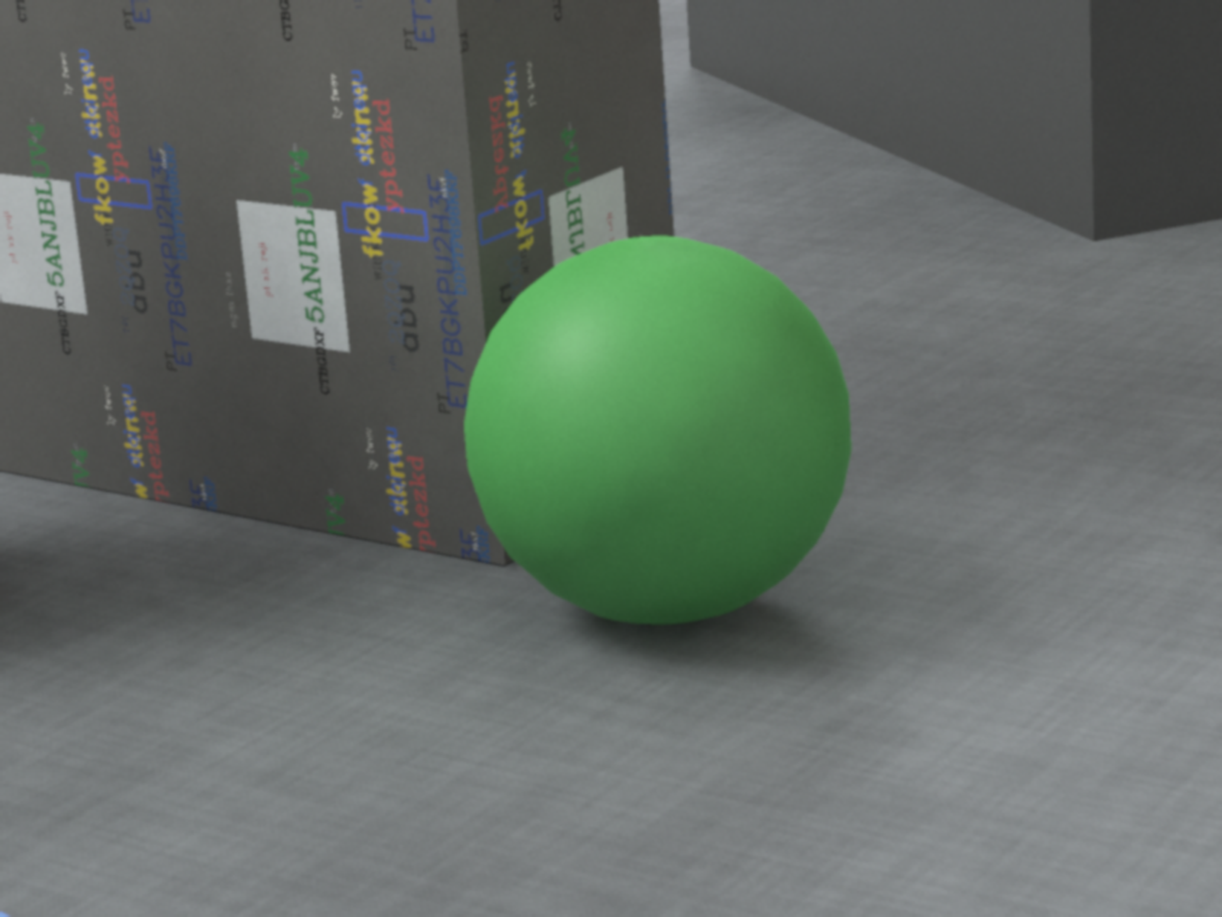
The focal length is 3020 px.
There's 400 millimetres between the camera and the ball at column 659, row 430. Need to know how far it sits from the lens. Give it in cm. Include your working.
Depth = 40.0 cm (as stated)
No estimate is needed, so the answer is 40.0 cm.
